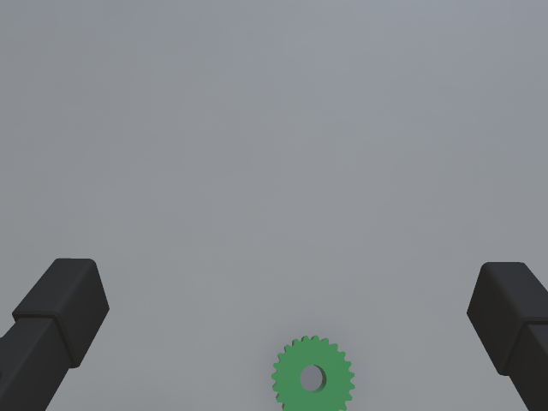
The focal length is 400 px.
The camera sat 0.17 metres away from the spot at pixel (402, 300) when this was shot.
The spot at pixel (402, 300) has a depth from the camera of 0.17 metres.
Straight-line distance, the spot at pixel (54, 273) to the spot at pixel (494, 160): 0.198 metres.
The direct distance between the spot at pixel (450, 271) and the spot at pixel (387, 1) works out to 0.161 metres.
